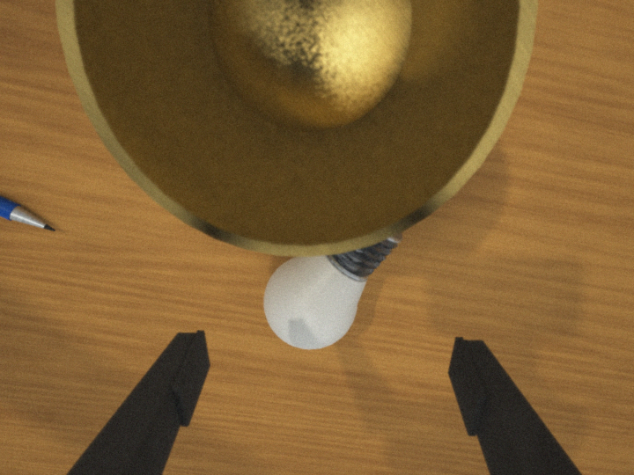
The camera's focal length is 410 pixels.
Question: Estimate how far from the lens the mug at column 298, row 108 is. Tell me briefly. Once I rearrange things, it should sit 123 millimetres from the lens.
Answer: About 172 millimetres from the camera.

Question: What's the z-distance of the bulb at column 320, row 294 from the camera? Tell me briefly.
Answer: Depth: 177 millimetres.

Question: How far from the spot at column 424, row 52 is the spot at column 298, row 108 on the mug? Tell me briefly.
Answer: About 58 millimetres, straight-line.

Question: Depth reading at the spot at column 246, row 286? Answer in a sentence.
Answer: It's 224 millimetres away.

